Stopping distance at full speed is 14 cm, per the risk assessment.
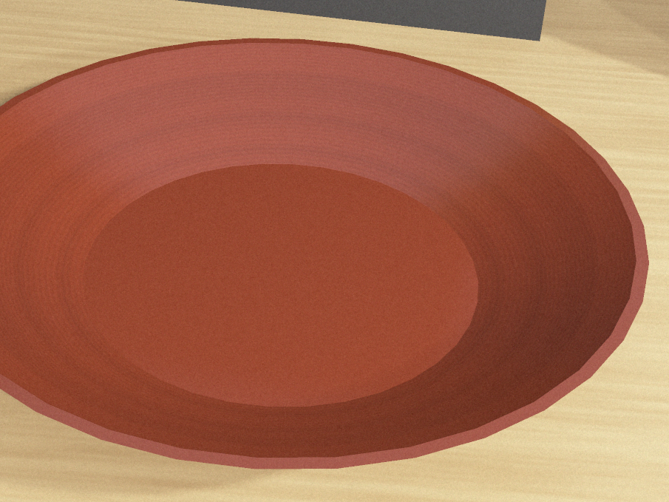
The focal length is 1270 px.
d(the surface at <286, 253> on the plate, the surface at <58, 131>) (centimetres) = 7.3
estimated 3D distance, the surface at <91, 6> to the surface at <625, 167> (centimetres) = 19.5
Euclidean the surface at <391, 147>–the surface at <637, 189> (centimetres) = 7.3
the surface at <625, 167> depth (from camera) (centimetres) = 37.9
